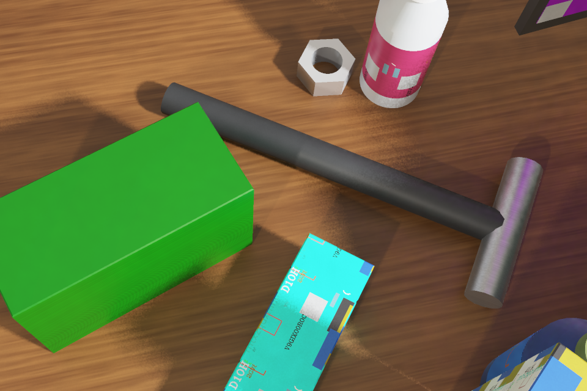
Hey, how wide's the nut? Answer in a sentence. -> The physical width of the nut comes out to 4.1 cm.
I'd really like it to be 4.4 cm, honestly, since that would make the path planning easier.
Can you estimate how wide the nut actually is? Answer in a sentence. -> For the nut, the width is 4.1 cm.
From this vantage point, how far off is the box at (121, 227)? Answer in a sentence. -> The camera sees the box at (121, 227) at a depth of 43.3 cm.
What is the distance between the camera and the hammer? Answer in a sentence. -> The camera is separated from the hammer by 53.6 cm.
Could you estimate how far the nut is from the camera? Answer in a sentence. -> In camera coordinates, the nut has a depth of 59.3 cm.
